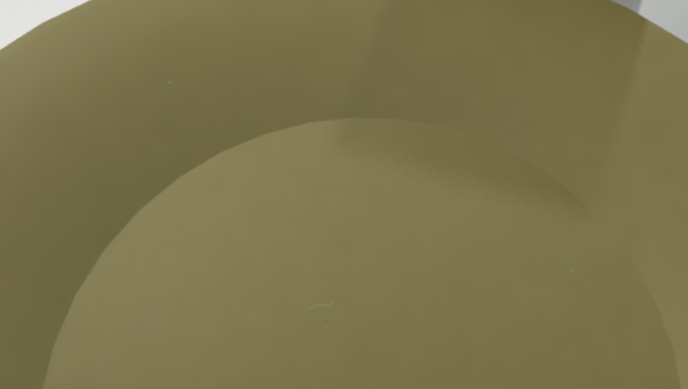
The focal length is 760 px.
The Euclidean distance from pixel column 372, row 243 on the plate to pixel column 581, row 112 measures 5.2 centimeters.
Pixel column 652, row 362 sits 13.4 centimeters from the camera.
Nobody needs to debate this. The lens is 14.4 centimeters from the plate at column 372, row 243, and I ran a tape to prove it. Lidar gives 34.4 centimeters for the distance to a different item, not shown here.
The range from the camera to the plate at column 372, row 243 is 14.4 centimeters.
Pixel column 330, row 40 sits 16.1 centimeters from the camera.
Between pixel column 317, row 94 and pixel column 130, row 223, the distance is 4.4 centimeters.
